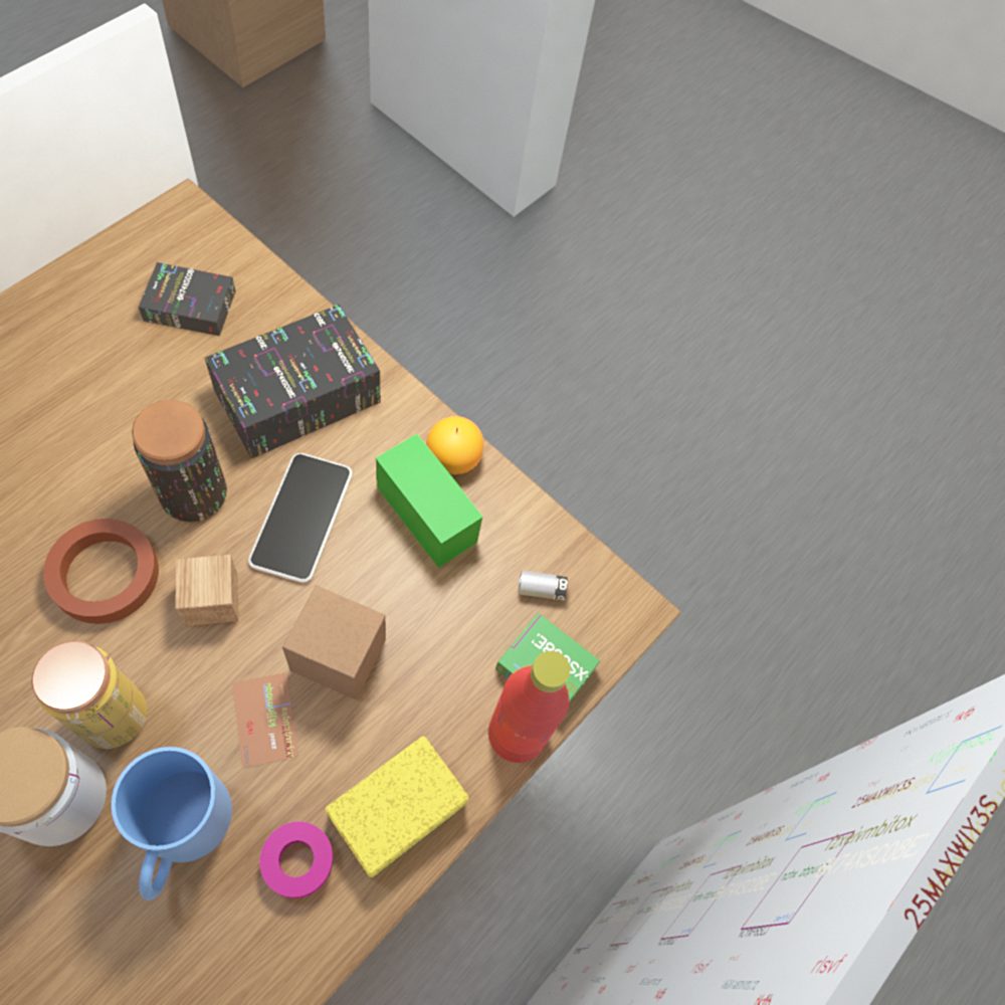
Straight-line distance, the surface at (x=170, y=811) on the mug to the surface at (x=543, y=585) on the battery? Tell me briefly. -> Roughly 0.426 metres in a straight line.
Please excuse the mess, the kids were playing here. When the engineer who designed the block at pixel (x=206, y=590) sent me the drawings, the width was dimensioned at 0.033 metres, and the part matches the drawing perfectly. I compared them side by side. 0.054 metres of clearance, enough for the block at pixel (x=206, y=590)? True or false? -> true
